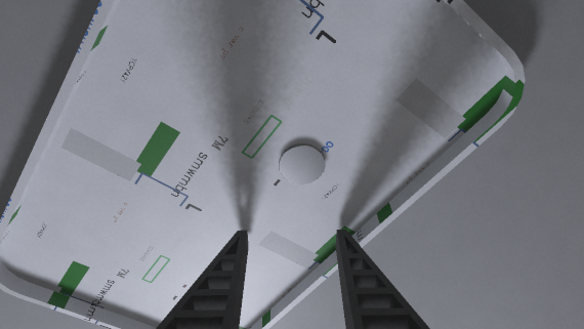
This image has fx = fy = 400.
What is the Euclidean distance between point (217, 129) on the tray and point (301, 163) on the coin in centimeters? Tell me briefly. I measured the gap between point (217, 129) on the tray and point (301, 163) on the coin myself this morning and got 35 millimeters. Straight line: 3.5 centimetres.
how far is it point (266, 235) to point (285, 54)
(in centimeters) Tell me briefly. 8.4 centimetres
